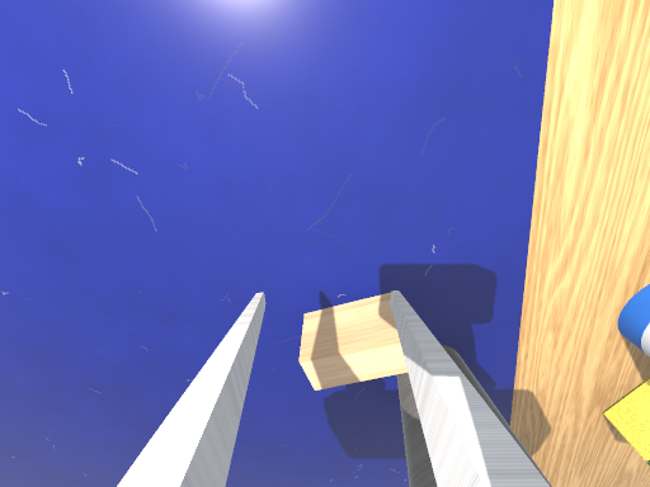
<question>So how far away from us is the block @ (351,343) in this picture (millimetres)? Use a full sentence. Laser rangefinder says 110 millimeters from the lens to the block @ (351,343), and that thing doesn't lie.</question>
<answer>The range from the camera to the block @ (351,343) is 110 millimeters.</answer>
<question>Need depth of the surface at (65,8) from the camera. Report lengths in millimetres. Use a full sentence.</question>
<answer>Seen from the camera, the surface at (65,8) lies at a depth of 81 millimeters.</answer>
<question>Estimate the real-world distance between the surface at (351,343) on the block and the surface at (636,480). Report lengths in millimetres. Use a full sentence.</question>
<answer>The vector from the surface at (351,343) on the block to the surface at (636,480) has a length of 292 millimeters.</answer>
